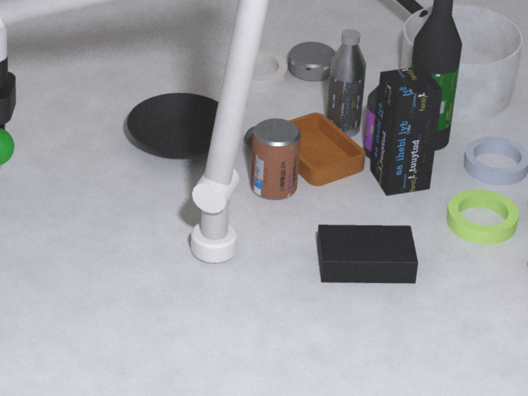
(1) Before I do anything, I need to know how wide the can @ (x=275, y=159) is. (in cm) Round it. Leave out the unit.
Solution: 7
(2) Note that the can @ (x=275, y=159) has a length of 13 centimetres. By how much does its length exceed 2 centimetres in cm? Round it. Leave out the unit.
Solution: 11
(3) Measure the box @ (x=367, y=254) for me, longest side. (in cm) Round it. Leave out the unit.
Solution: 15
